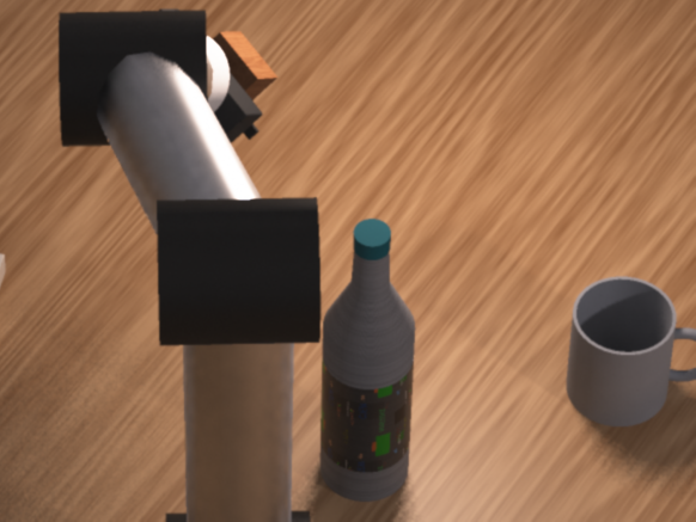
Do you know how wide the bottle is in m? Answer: 0.07 m
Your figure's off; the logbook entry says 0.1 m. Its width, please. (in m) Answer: 0.1 m
